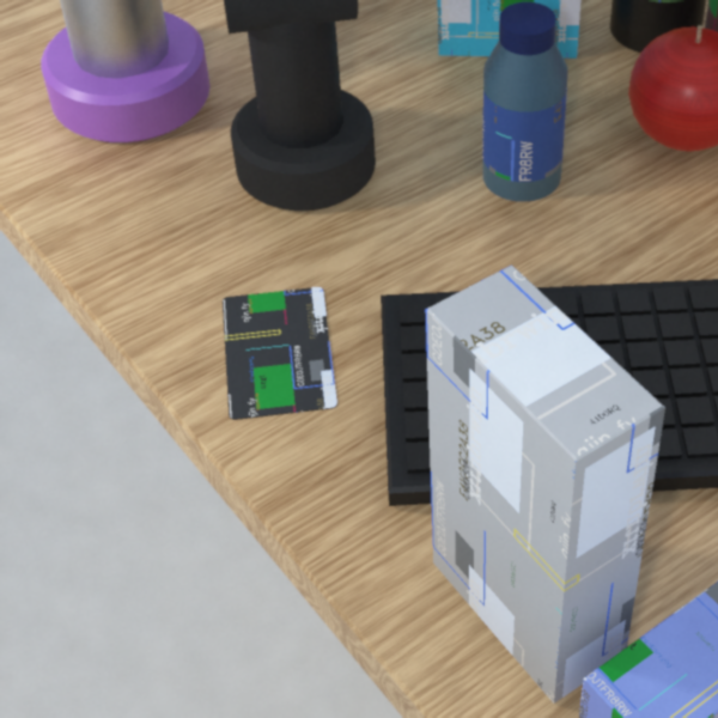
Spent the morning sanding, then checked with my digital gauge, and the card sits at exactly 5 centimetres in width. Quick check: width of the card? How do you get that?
True size = 5.0 cm (as stated)
No estimate is needed, so the answer is 5.0 cm.
